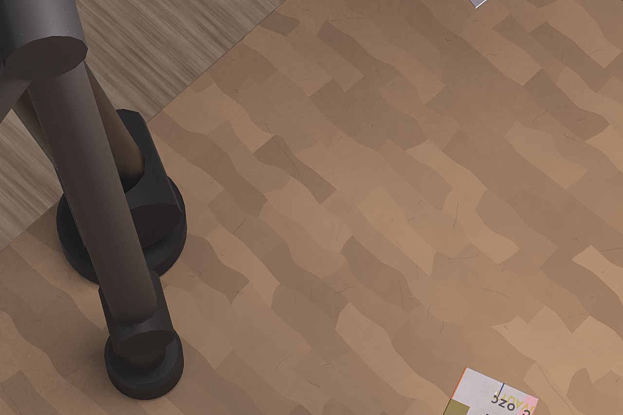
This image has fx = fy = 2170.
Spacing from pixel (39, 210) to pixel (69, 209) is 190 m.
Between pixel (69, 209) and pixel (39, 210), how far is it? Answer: 190 m can't be right. It looks like about 0.79 m.
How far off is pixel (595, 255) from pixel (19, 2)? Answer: 0.81 m.
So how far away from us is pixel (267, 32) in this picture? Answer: 2.07 m.
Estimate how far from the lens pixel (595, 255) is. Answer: 1.98 m.
